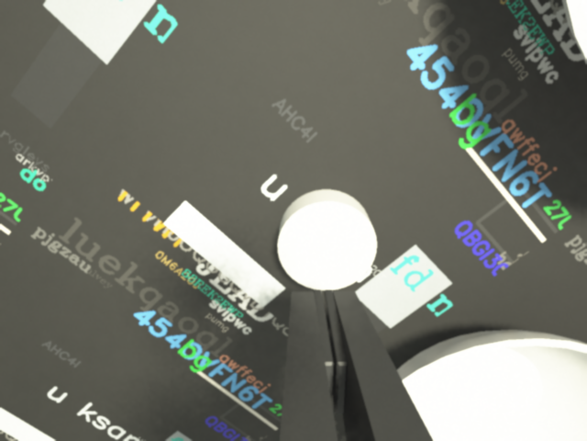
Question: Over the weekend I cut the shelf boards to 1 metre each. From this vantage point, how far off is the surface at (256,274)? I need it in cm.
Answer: Around 17.6 cm.

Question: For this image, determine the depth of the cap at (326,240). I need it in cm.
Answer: Around 15.2 cm.

